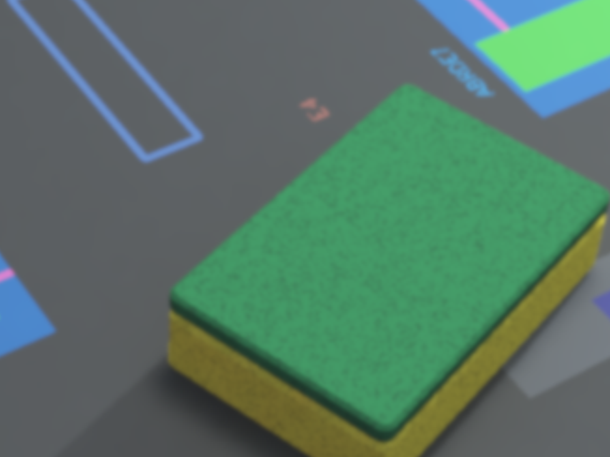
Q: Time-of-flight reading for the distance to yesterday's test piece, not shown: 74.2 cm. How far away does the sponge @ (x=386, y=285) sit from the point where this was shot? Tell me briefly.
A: Maybe 43.2 cm.
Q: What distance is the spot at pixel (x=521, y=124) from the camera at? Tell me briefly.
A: Looks like 51 cm.
